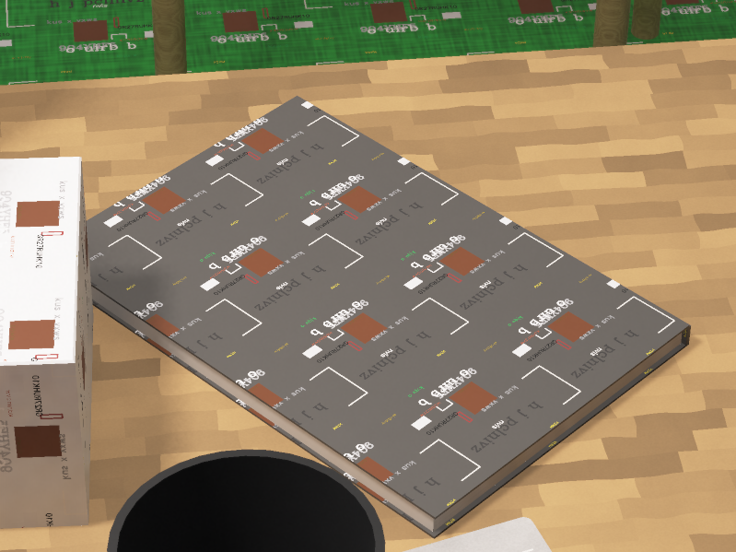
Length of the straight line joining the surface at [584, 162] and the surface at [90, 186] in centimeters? It's about 20.6 centimeters.
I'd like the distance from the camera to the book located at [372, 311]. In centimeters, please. Close to 98 centimeters.
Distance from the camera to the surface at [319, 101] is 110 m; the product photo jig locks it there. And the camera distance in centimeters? That 110 m doesn't fit this picture. I'd estimate 110.2 centimeters.
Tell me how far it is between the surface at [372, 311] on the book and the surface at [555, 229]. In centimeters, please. Around 9.9 centimeters, point to point.
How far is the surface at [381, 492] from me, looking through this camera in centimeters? Roughly 91.5 centimeters from the viewpoint.
